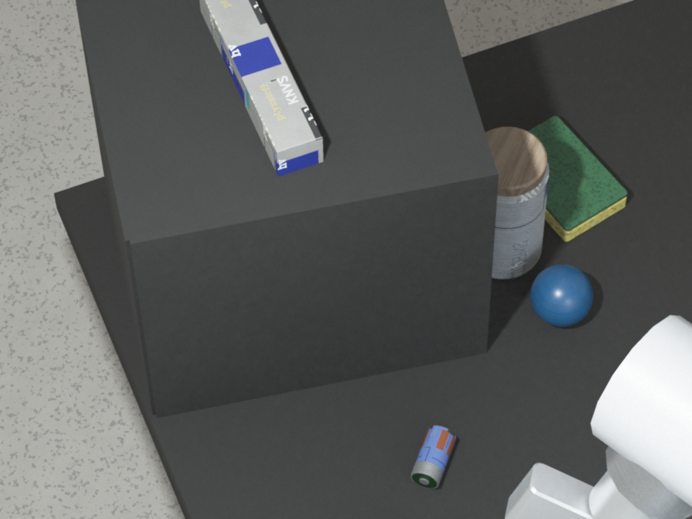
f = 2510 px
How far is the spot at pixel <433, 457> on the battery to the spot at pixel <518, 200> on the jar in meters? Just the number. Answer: 0.24
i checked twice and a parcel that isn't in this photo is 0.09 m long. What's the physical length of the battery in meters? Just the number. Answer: 0.06
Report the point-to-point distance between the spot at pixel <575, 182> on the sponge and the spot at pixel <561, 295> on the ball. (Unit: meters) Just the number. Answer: 0.15
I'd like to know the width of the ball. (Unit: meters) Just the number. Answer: 0.06
